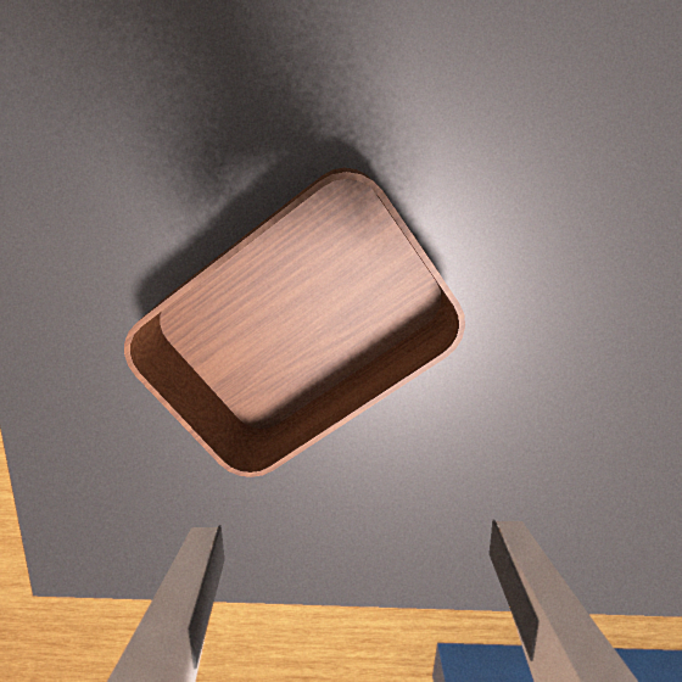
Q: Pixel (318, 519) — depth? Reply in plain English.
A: 0.396 m or so.
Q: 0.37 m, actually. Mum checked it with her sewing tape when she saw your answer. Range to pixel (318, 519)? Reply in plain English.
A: It's 0.37 m away.
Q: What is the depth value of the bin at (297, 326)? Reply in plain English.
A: Depth: 0.318 m.
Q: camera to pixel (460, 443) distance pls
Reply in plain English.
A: Depth: 0.35 m.
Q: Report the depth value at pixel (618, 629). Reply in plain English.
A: The camera is 1.327 m from pixel (618, 629).
